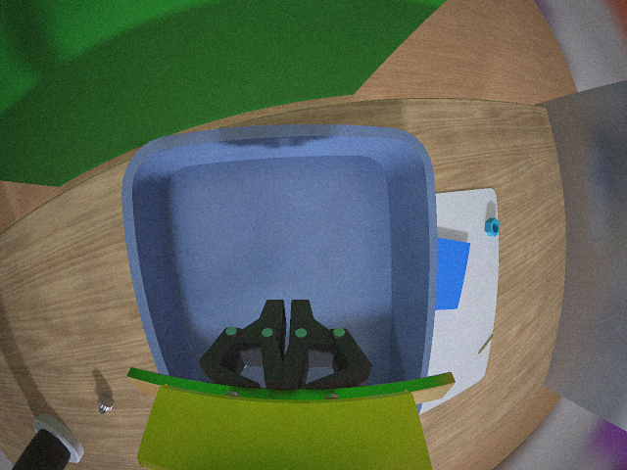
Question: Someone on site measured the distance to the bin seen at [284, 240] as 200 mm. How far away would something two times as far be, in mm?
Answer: That would be 400 mm.

